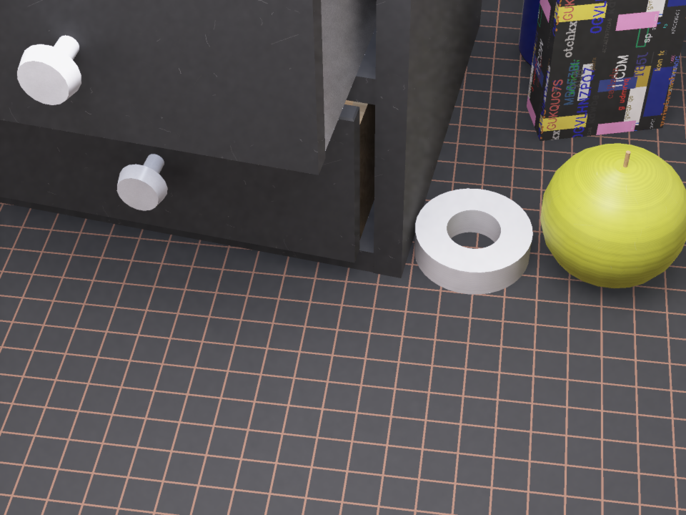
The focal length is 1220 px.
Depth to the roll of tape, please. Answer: Approximately 70 cm.
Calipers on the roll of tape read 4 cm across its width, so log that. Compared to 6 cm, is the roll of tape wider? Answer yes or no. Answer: No.
